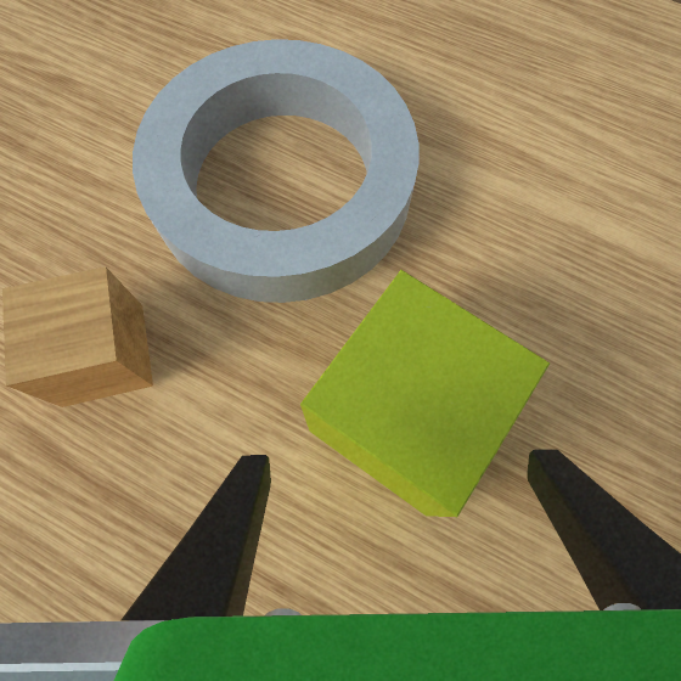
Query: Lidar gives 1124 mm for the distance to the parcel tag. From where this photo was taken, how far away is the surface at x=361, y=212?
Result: 193 mm
